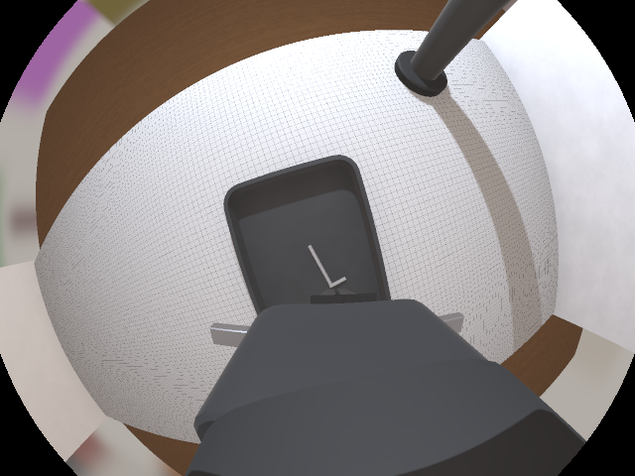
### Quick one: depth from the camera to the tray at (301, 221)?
0.259 m.

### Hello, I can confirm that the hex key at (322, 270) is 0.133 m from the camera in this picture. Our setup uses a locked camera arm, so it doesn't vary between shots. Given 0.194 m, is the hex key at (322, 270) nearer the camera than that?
Yes.

